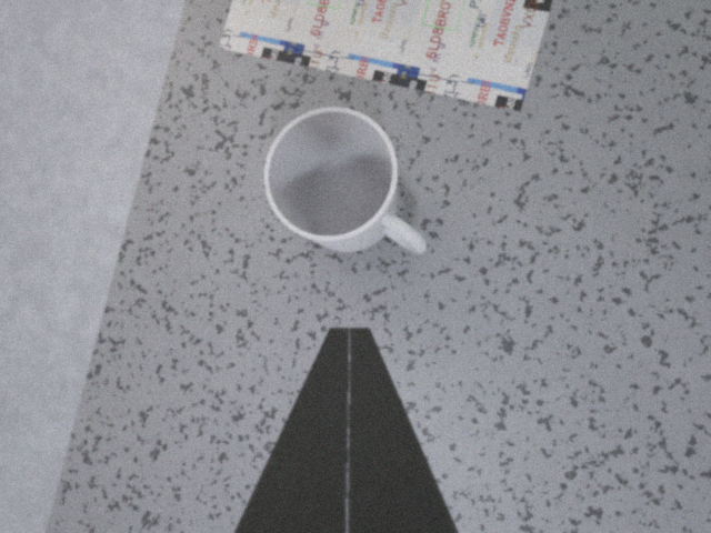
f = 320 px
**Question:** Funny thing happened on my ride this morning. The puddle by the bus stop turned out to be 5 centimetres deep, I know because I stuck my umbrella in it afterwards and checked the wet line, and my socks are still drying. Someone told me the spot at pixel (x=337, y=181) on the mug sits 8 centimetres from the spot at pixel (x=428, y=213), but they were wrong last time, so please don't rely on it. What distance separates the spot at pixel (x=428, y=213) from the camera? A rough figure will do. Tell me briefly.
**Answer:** Around 29 centimetres.

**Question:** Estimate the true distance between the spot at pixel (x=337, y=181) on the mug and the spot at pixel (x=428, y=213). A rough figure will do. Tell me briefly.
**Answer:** My estimate is 9 centimetres.

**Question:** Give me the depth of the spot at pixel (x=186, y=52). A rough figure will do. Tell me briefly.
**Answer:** About 32 centimetres from the camera.

